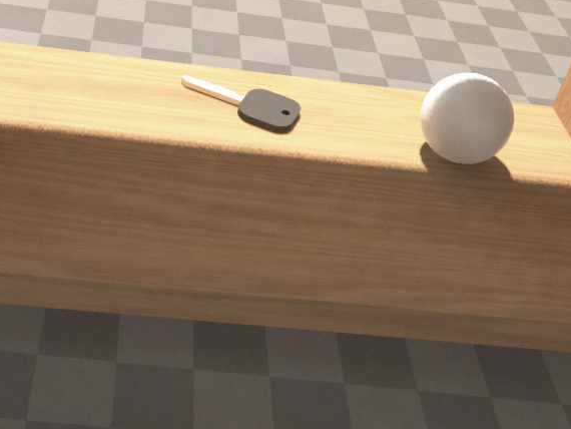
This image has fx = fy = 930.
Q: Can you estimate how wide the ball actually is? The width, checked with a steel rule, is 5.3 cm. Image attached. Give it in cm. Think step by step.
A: Real size: about 5.3 cm (from the question)
No estimate is needed, so the answer is 5.3 cm.
